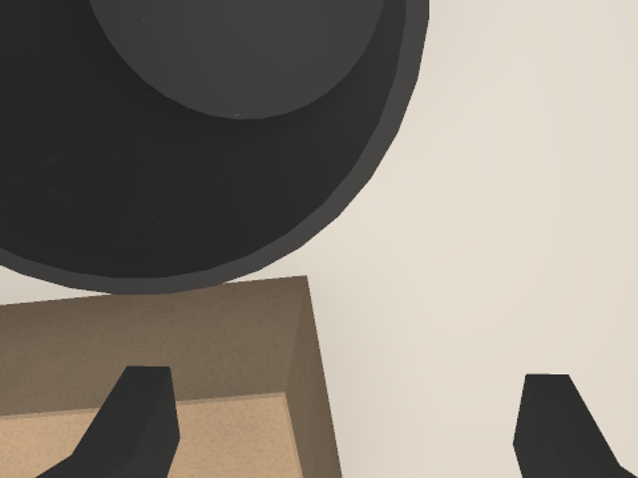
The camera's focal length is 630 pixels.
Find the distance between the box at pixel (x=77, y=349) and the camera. Approx. 192 mm
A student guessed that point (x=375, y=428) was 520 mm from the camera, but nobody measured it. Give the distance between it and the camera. Approx. 241 mm
